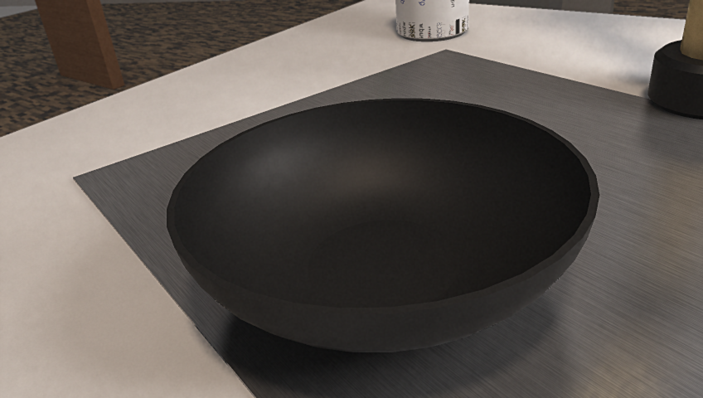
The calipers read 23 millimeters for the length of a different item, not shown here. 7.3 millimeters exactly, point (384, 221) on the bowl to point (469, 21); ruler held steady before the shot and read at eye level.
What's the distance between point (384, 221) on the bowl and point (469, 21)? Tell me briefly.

About 411 millimeters, going by the photo. Is 7.3 millimeters a typo?

